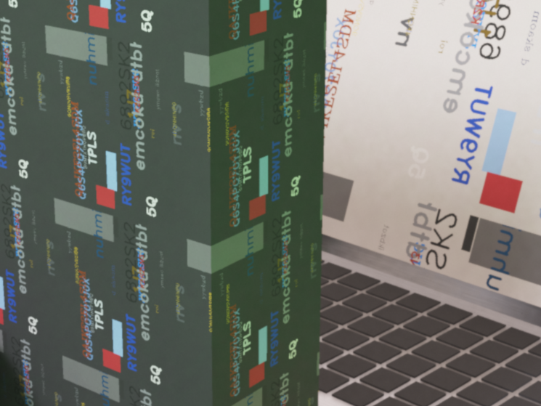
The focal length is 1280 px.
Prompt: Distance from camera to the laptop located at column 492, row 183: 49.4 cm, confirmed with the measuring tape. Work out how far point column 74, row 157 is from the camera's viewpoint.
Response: The depth at point column 74, row 157 is 29.6 cm.

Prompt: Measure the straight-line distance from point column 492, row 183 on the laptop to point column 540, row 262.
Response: Going straight from point column 492, row 183 on the laptop to point column 540, row 262 covers 3.6 cm.

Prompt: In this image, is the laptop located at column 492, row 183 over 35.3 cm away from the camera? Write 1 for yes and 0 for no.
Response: 1

